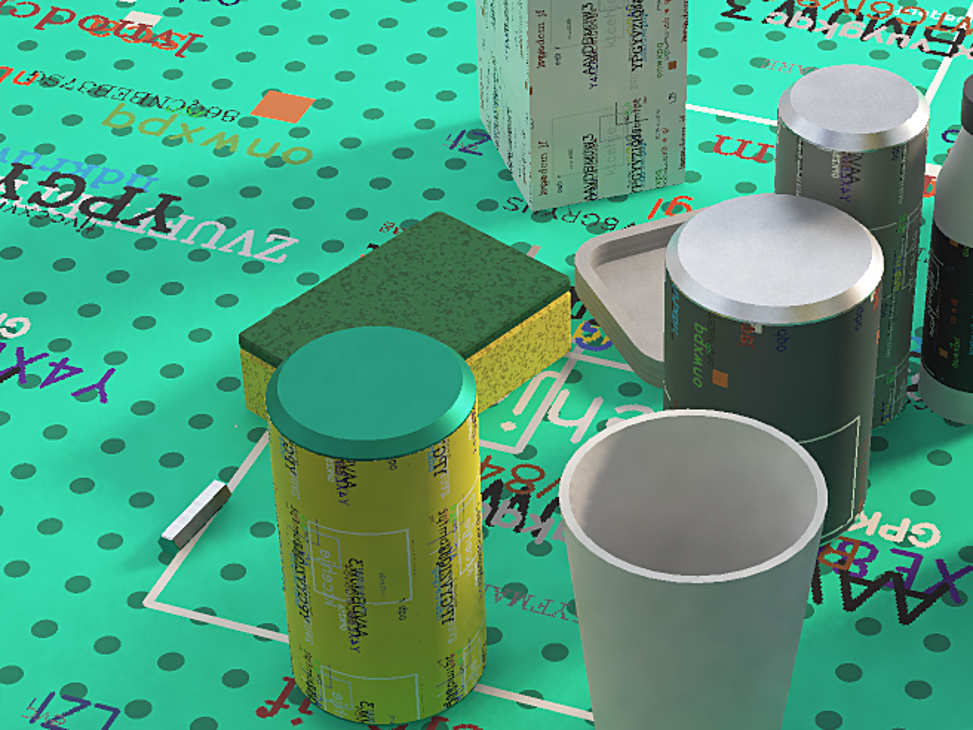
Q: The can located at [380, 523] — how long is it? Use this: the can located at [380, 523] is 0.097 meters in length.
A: 0.097 meters
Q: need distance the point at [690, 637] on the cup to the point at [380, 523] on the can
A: 0.078 meters
